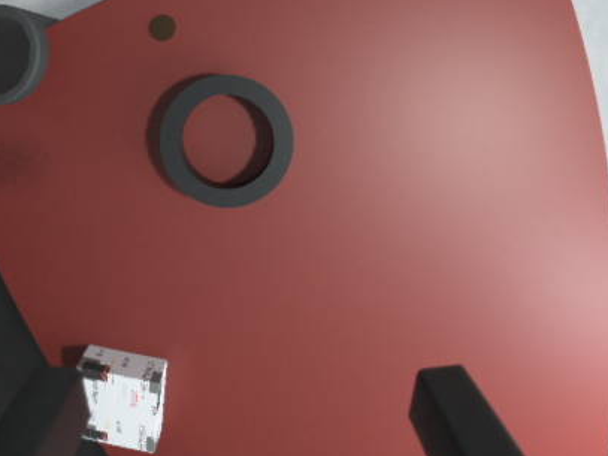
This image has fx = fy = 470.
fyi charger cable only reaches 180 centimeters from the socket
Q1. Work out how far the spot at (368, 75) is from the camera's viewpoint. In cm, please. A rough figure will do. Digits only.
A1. 38

